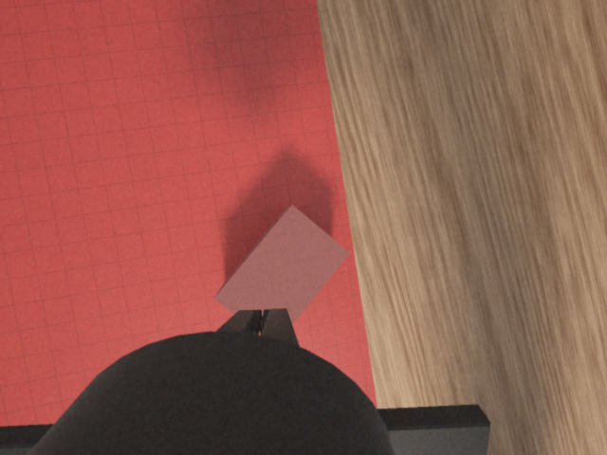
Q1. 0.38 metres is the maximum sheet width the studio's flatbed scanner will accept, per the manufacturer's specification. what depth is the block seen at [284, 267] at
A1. The depth is 0.196 metres.

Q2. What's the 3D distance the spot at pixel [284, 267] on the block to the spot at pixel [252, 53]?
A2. roughly 0.158 metres

